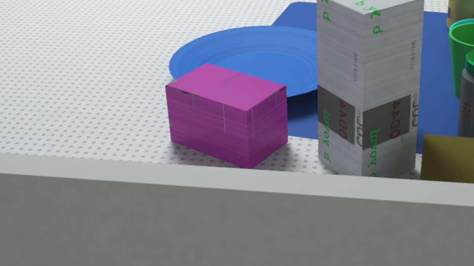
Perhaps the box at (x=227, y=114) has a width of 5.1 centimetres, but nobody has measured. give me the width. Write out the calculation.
Depth ≈ 79.3 cm
Opposite edges: (214, 156), (238, 72)
Span in pixels = √((238 − 214)² + (156 − 72)²) = 87 px
Focal length ≈ 730 px
True span = depth × span in pixels / focal length = 79.3 × 87 / 730 = 9.5 cm
